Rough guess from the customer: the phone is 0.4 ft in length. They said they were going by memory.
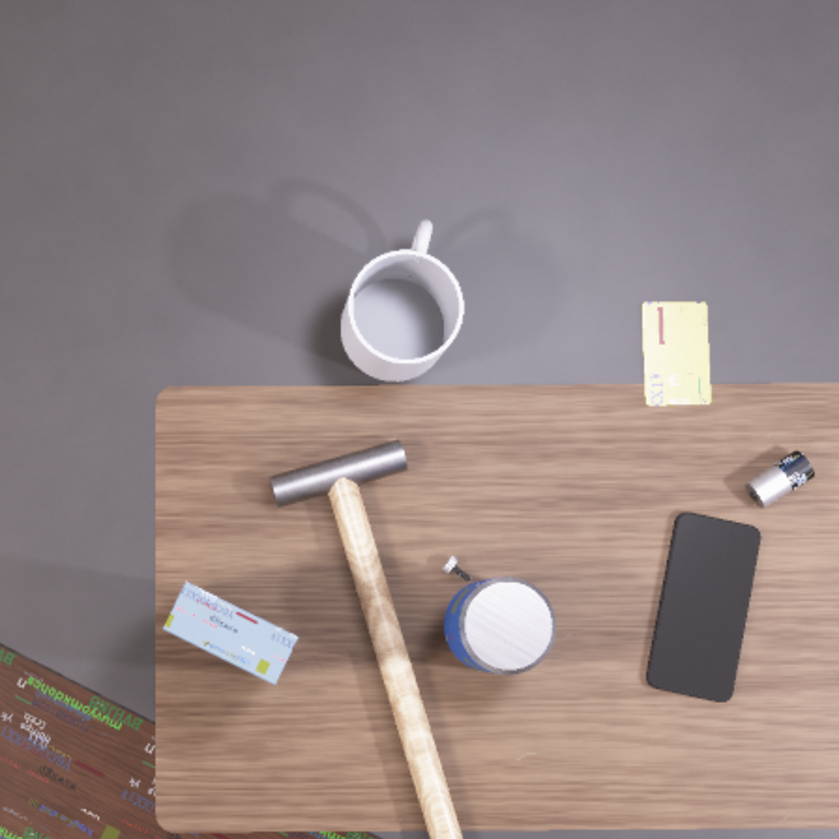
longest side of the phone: 0.5 ft
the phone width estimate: 0.2 ft
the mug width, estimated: 0.3 ft
